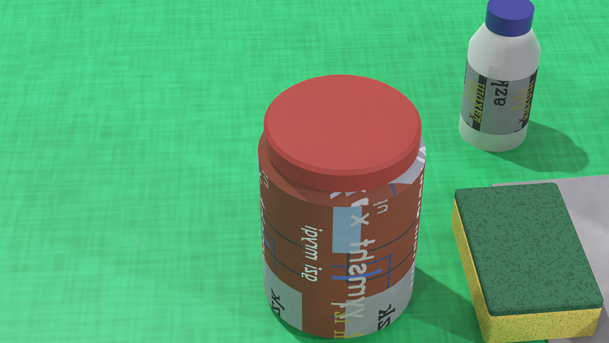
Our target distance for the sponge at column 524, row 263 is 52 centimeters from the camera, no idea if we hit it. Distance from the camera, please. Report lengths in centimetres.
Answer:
About 59.8 centimeters
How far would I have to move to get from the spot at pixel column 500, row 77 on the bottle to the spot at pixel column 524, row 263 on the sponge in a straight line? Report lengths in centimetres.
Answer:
About 13.9 centimeters
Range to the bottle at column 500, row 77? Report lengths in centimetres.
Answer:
About 67.8 centimeters
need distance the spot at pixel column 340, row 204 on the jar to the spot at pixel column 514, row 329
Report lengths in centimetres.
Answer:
About 13.8 centimeters
